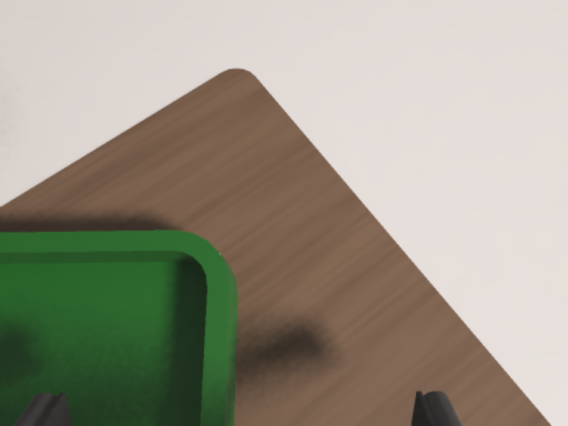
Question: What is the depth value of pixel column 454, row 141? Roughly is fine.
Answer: Close to 19 centimetres.

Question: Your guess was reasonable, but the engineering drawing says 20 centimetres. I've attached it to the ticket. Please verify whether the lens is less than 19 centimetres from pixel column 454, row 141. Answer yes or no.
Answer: No

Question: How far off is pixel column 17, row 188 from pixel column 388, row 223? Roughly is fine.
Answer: It comes to 18 centimetres.

